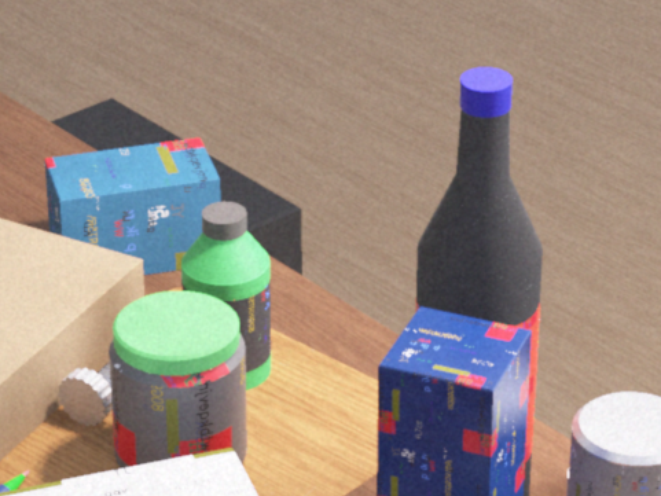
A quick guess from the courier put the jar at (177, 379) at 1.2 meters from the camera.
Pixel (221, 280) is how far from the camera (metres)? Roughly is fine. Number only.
1.7
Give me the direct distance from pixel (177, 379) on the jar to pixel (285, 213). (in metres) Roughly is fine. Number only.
1.4
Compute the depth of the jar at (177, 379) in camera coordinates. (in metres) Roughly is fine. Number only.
1.6
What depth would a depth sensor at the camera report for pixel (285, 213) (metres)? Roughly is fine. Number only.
3
